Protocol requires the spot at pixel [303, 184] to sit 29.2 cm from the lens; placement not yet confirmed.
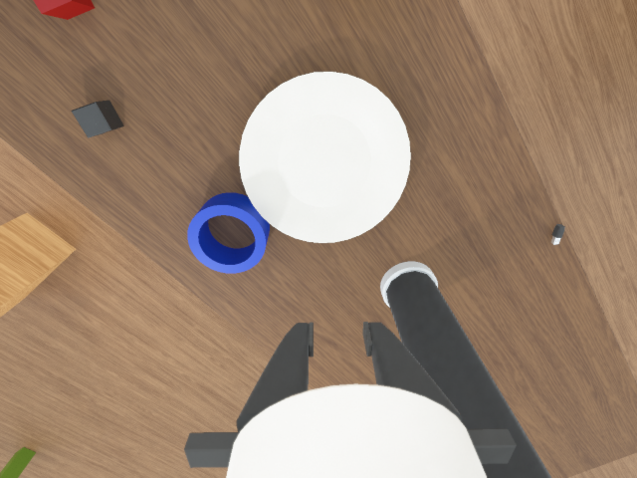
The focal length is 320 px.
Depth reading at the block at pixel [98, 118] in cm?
About 36.6 cm
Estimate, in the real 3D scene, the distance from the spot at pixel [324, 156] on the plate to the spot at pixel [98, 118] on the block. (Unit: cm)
About 27.1 cm
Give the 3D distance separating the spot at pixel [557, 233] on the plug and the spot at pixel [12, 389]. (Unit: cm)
About 269.7 cm
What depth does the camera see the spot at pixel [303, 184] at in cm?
About 43.9 cm
